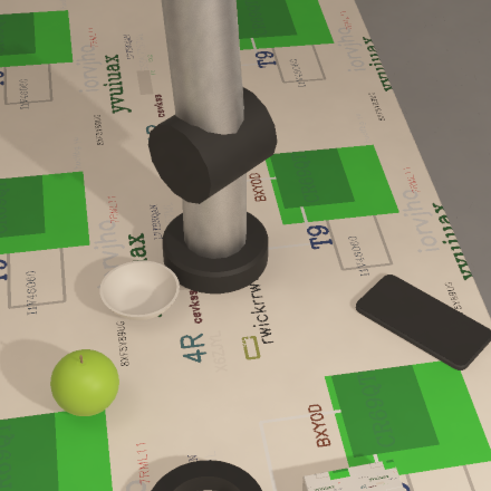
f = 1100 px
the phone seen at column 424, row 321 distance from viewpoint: 124cm
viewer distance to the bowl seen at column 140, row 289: 125cm
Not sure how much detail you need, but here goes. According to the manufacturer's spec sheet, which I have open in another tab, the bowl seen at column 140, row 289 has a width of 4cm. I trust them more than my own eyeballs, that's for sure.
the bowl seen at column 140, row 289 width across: 4cm
